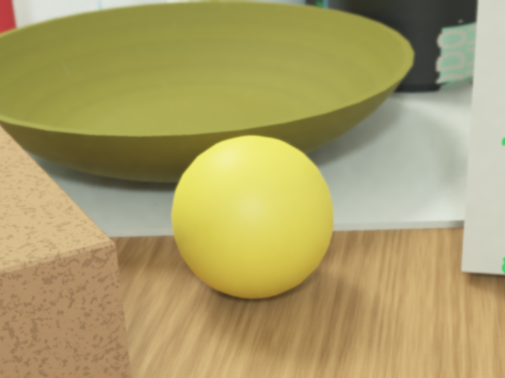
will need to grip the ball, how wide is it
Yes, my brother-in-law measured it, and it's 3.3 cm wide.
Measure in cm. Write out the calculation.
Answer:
True span: about 3.3 cm (from the question)
So the width is 3.3 cm.
